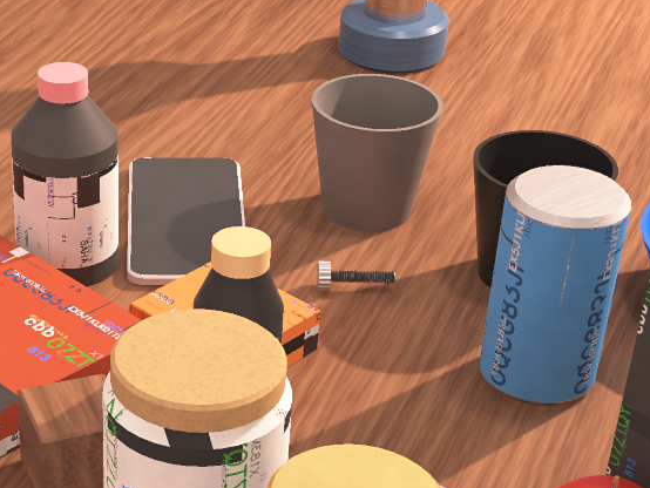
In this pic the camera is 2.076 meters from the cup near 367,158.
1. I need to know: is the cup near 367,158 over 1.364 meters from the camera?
Yes.
